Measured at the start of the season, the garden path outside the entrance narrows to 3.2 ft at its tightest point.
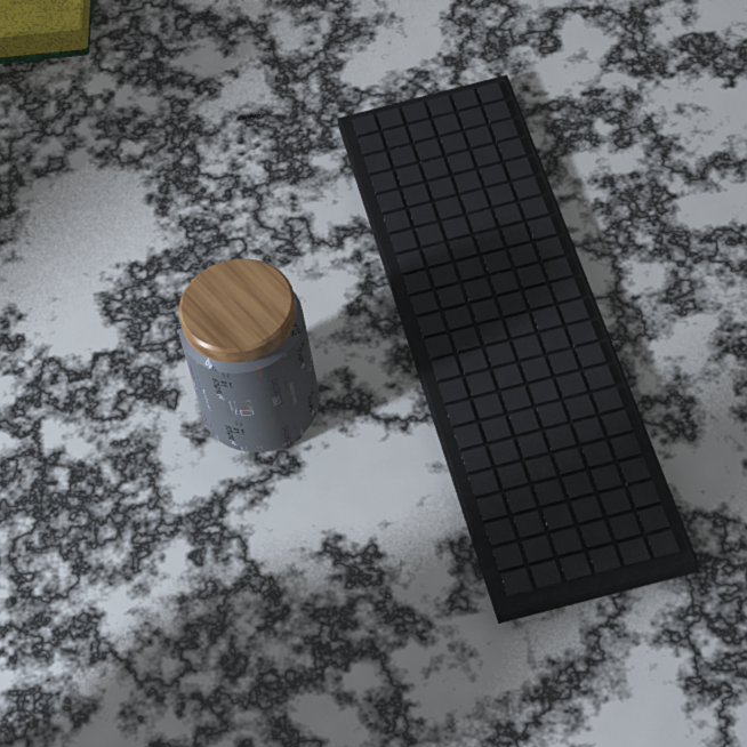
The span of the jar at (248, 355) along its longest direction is 0.4 ft.
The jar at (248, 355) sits 4.4 ft from the camera.
